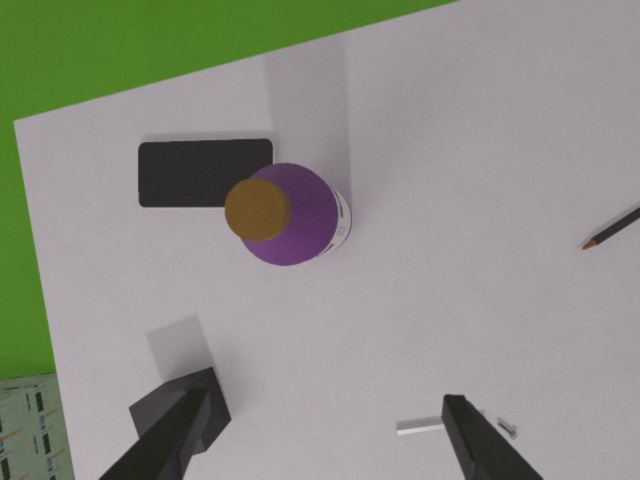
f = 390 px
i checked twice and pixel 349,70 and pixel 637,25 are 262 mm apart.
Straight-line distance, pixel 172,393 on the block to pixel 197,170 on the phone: 225 mm.
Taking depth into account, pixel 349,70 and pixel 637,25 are 262 mm apart.
